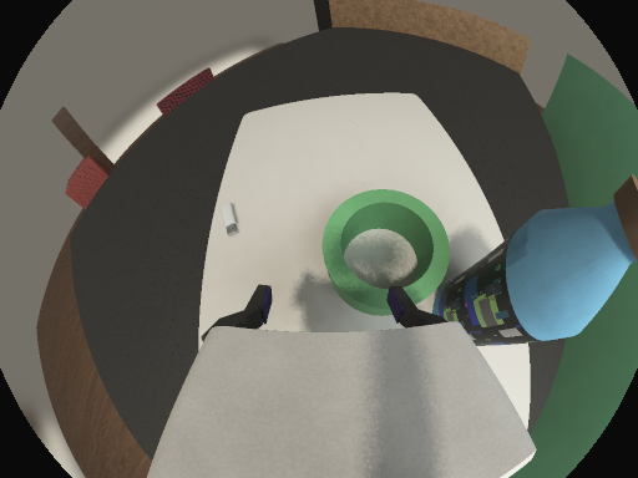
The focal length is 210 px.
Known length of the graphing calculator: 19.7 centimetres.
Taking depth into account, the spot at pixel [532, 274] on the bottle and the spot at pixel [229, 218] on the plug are 27.5 centimetres apart.
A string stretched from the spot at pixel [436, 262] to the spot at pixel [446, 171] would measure 16.7 centimetres.
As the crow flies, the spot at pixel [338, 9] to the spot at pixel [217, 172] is 133.9 centimetres.
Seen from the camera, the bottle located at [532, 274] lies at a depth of 5.7 centimetres.
